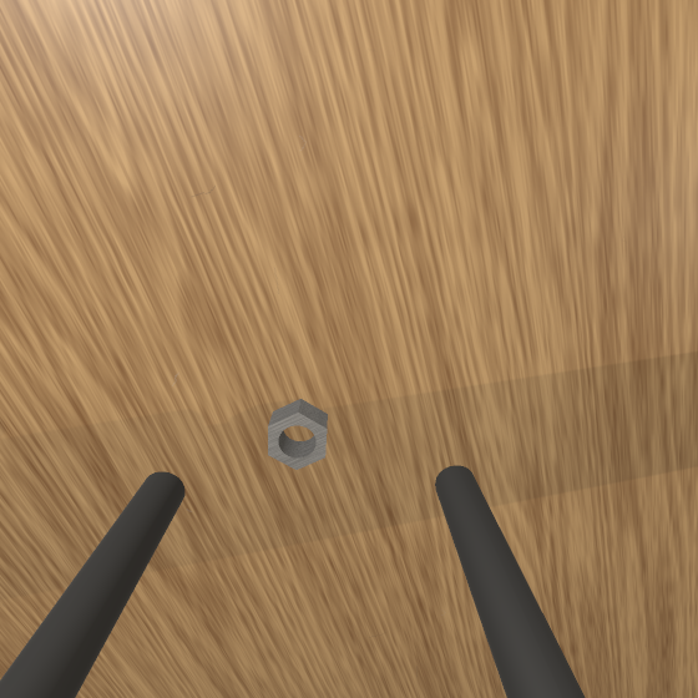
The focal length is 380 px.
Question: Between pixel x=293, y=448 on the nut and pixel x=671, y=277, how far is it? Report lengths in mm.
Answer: 182 mm.

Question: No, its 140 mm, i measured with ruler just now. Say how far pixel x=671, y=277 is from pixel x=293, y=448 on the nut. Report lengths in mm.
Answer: 140 mm.

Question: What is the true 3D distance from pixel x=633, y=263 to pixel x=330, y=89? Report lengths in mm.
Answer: 109 mm.

